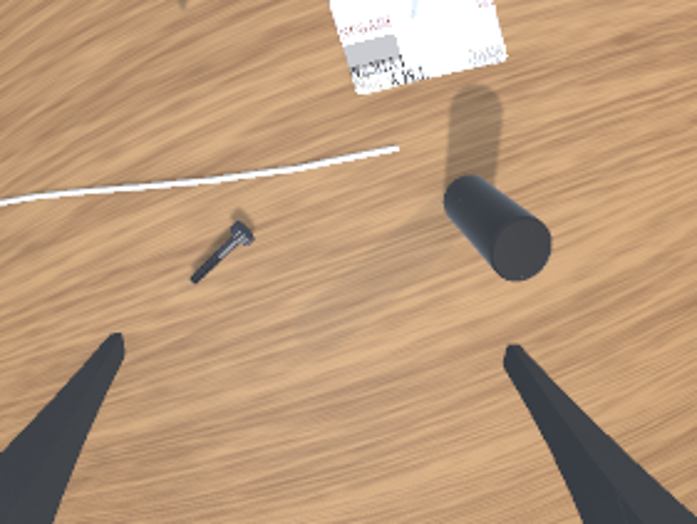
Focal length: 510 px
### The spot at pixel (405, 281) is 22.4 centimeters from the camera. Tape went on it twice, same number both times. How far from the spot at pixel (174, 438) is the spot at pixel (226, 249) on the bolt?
11.7 centimeters

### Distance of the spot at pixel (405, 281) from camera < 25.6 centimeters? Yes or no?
yes

